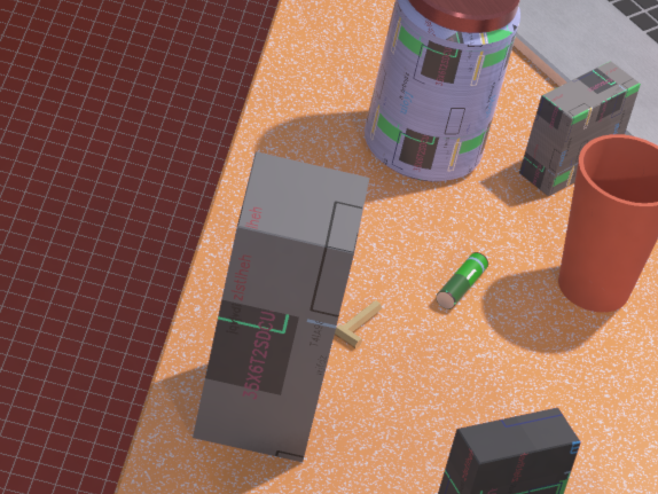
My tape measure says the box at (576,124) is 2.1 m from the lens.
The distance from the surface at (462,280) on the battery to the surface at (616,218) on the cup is 0.1 m.
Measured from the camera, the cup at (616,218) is 2 m away.
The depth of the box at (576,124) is 2.1 m.
